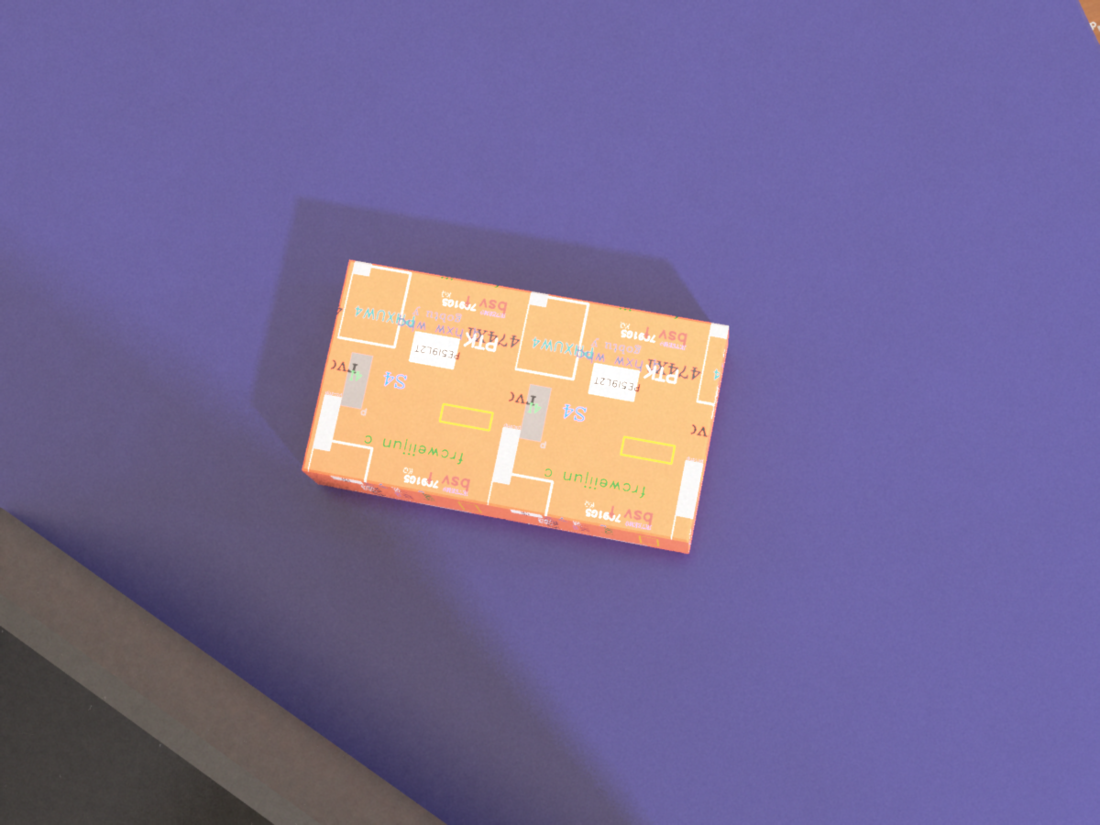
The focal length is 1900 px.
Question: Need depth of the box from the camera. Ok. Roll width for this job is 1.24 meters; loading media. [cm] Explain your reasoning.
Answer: Actual span ≈ 8.2 cm
Edges: (494, 516), (536, 293)
Apparent span = √((536 - 494)² + (516 - 293)²) = 227 px
Distance from the camera = focal length · actual span / apparent span = 1900 · 8.2 / 227 = 68.6 cm
